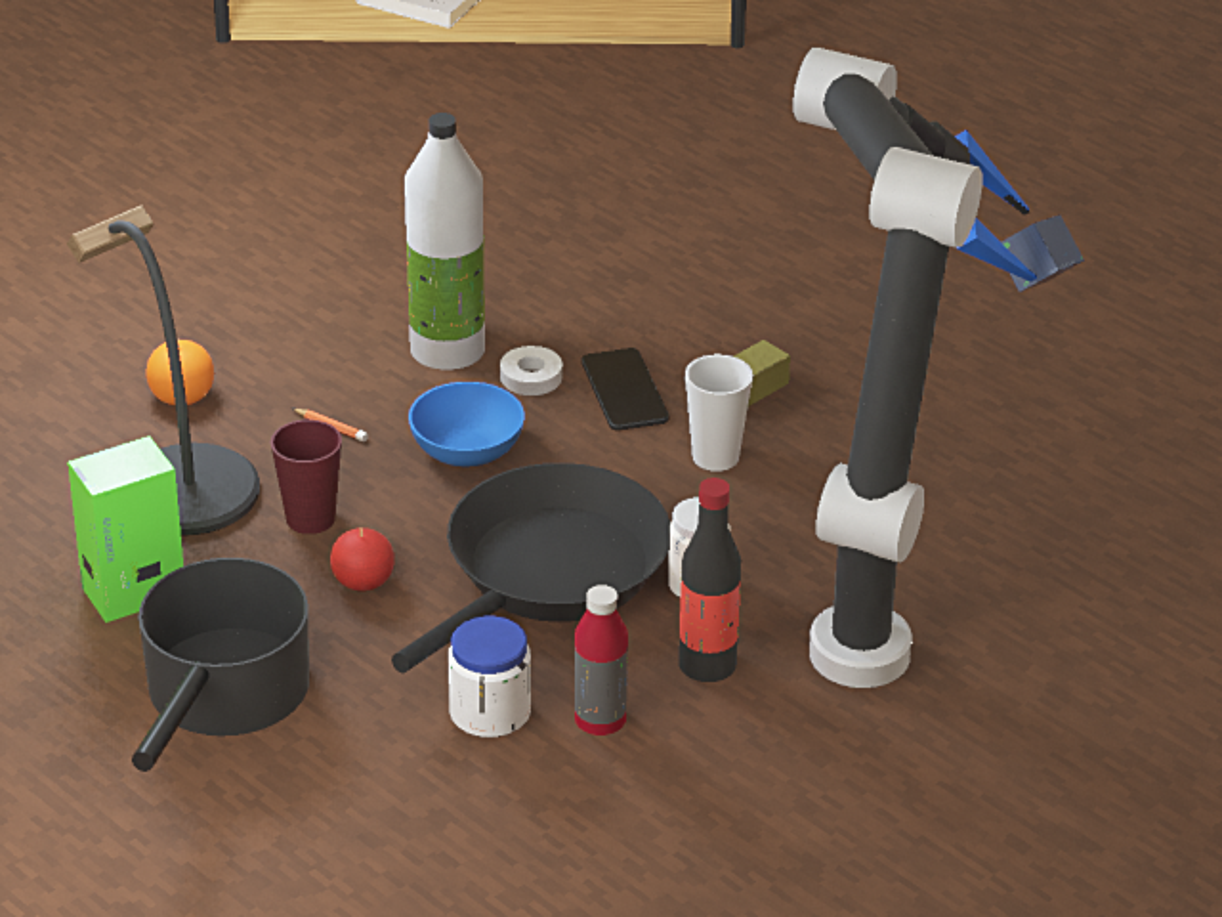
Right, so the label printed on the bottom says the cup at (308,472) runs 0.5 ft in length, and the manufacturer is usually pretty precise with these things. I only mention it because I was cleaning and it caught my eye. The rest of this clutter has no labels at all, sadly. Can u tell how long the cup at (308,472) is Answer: 0.5 ft
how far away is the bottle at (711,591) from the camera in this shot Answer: roughly 13.3 ft
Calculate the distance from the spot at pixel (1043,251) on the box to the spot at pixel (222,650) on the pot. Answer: roughly 4.1 ft
